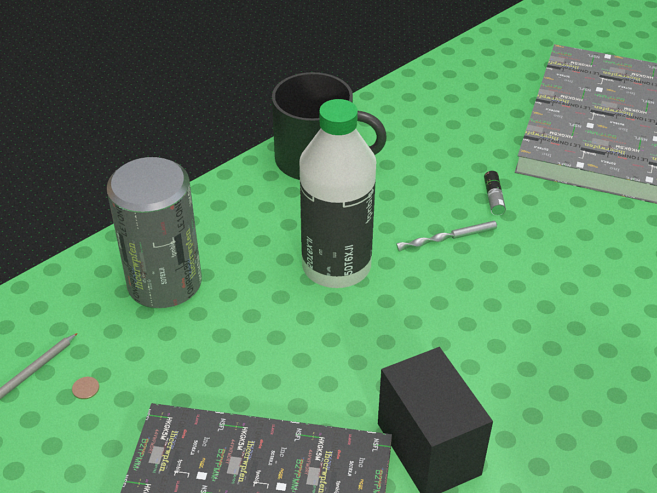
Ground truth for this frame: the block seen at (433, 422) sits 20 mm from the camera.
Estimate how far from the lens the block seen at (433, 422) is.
Roughly 681 mm. The 20 mm figure must have the wrong number or unit.
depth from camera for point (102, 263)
887 mm.
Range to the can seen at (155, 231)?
778 mm.
